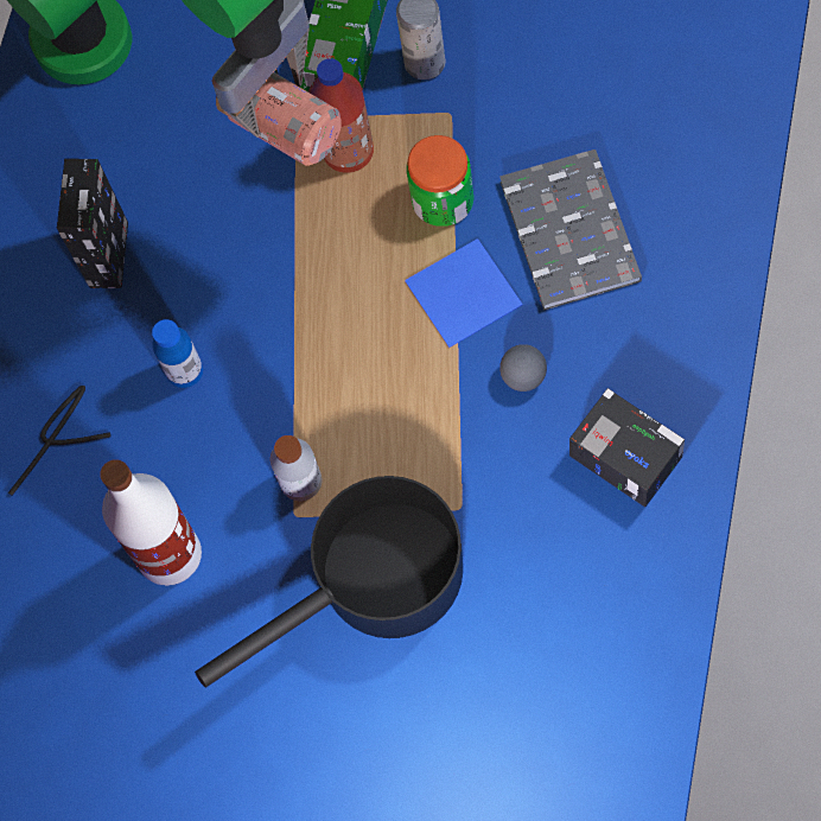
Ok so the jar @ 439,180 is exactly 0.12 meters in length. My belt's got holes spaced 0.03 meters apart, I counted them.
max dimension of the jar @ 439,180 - 0.12 meters
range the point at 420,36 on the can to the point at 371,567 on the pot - 0.68 meters
